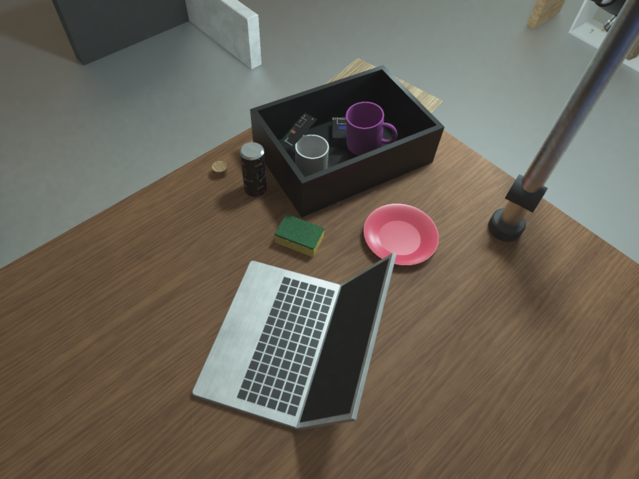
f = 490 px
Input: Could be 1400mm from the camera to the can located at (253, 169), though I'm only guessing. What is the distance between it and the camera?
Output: Approx. 1068mm.
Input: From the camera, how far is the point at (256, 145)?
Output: Approx. 1063mm.
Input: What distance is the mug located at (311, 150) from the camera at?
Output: Approx. 1199mm.
